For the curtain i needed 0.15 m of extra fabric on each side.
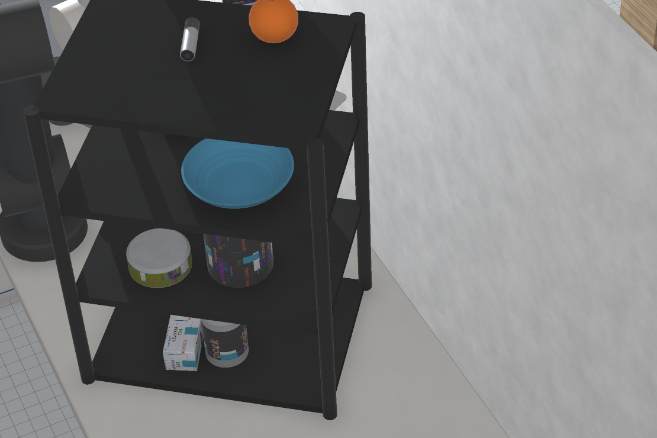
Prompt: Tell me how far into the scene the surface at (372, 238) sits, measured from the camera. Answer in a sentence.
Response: Relative to the camera, the surface at (372, 238) sits at a depth of 3.42 m.

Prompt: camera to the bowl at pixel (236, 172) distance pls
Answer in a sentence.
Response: The camera is separated from the bowl at pixel (236, 172) by 2.06 m.

